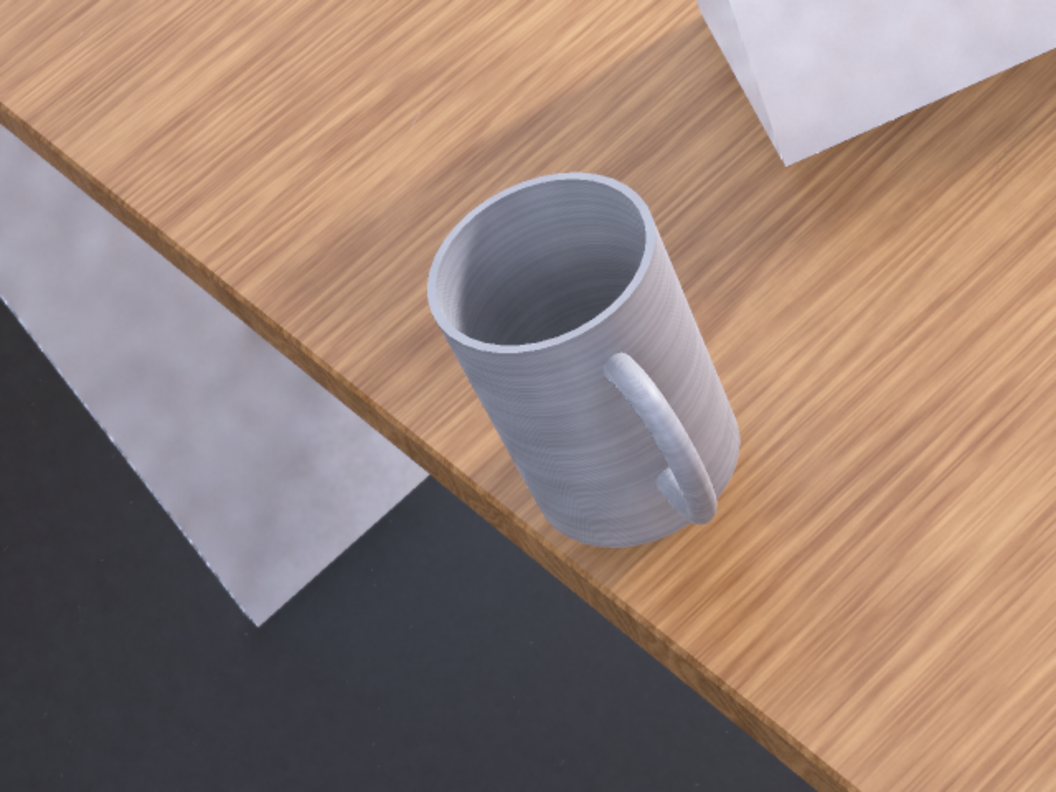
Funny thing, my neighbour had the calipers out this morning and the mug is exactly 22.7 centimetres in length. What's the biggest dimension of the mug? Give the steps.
Actual size = 22.7 cm (from the question)
No estimate is needed, so the answer is 22.7 cm.
